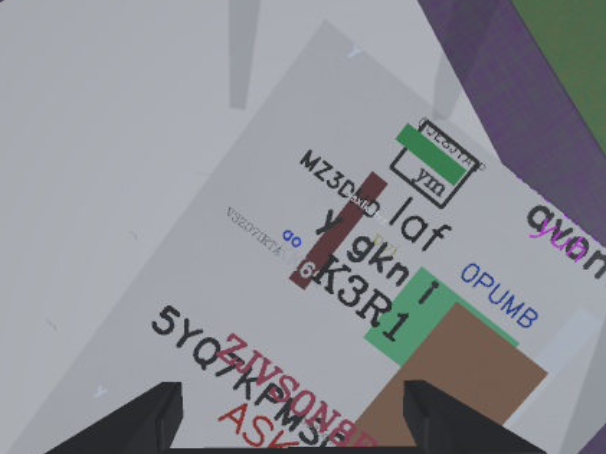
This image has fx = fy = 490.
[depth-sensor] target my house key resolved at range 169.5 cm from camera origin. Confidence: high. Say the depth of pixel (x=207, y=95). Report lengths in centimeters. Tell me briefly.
Approximately 21.3cm.
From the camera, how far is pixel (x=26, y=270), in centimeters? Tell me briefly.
It's roughly 21.8cm from the lens.
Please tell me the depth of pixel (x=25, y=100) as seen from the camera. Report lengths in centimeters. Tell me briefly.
21.4cm.
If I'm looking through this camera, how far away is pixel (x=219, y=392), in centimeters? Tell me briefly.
Around 22cm.
